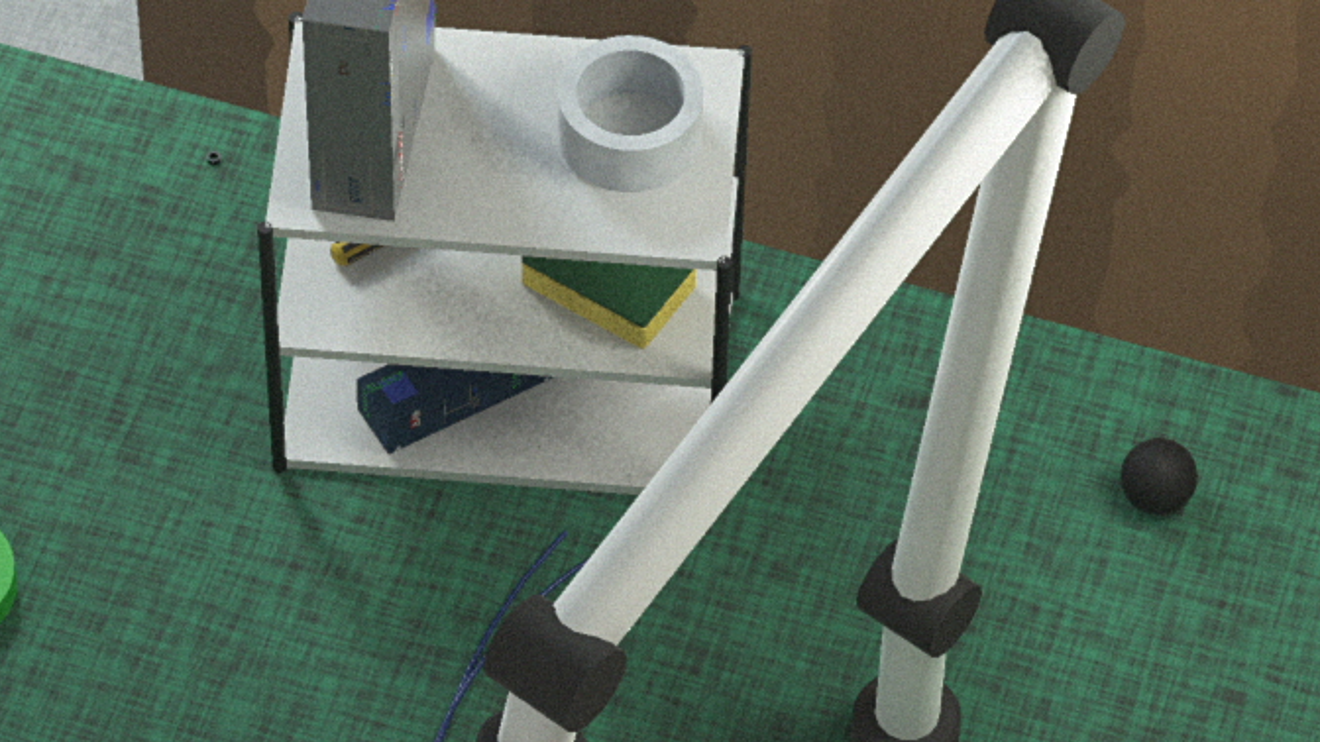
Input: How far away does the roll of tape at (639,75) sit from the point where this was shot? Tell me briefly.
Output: 13.6 ft or so.
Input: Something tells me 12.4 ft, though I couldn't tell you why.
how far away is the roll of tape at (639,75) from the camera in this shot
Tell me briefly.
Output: Estimated at 13.6 ft.
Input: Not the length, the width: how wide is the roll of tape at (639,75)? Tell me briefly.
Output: Just about 0.3 ft.
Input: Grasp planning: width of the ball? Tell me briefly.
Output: 0.2 ft, roughly.
